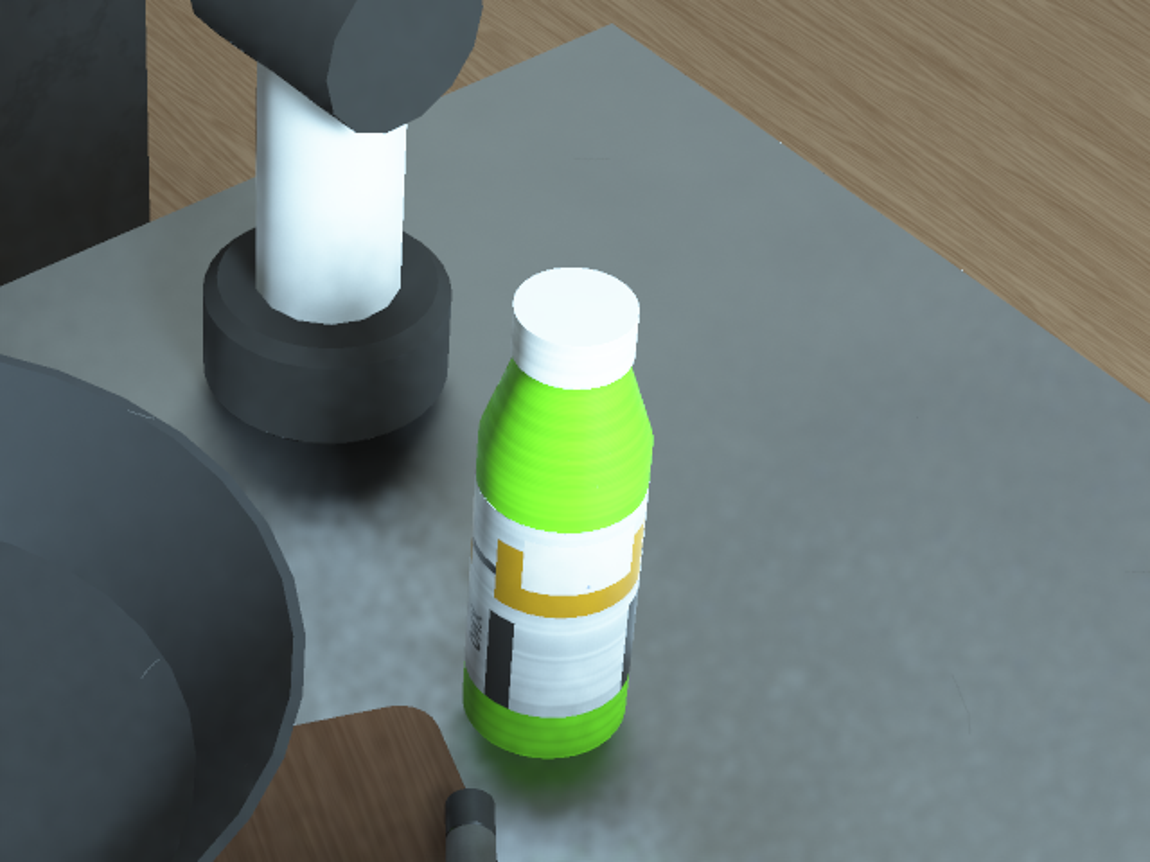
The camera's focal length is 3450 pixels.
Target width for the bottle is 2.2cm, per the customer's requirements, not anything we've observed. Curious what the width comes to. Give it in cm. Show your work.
Depth ≈ 84.7 cm
Endpoints: (472, 506), (644, 519)
Size in the image = √((644 - 472)² + (519 - 506)²) = 172 px
Actual size = depth × size in the image / focal length = 84.7 × 172 / 3450 = 4.2 cm
